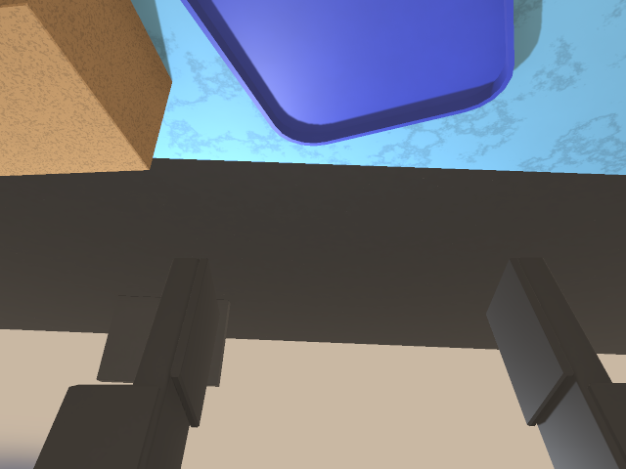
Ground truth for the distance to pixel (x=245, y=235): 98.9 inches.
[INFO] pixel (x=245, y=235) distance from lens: 98.9 inches
